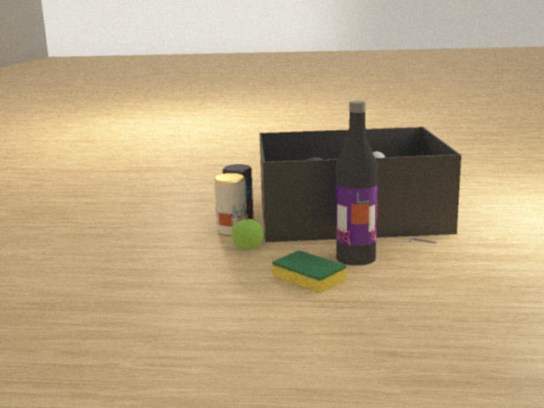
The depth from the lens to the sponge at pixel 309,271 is 116 centimeters.
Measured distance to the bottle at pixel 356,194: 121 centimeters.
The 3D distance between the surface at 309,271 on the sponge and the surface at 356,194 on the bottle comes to 17 centimeters.
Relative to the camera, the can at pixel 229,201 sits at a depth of 140 centimeters.
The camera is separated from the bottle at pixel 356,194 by 121 centimeters.
